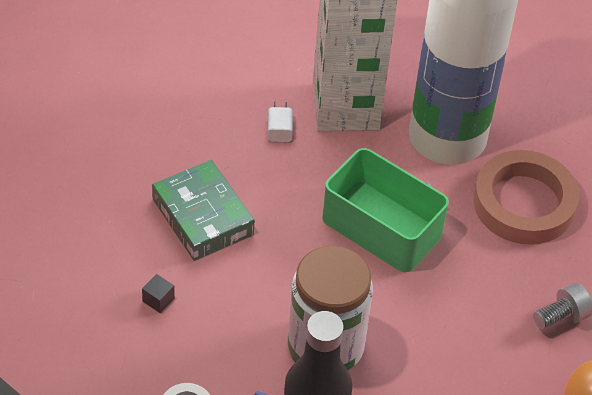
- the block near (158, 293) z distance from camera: 5 feet
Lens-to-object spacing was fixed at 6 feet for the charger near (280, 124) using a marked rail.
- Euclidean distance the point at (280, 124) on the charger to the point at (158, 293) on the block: 1 foot
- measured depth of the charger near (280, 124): 6 feet
